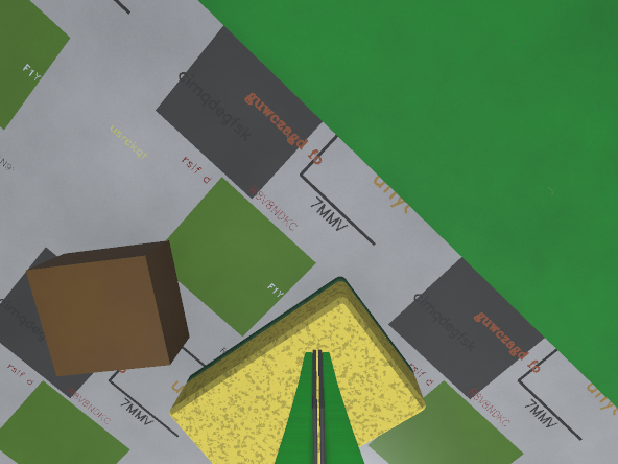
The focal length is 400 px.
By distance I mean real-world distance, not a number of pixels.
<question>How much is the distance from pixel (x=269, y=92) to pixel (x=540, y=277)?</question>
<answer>About 6.1 inches apart.</answer>
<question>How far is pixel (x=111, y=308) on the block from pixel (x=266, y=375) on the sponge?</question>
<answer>Just about 2.9 inches.</answer>
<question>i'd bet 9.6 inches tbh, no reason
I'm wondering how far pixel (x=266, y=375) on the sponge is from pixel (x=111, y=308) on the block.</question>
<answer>Approximately 2.9 inches.</answer>
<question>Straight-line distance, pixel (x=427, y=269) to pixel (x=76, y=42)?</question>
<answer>~7.5 inches</answer>
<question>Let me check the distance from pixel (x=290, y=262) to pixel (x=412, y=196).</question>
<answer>Straight line: 2.6 inches.</answer>
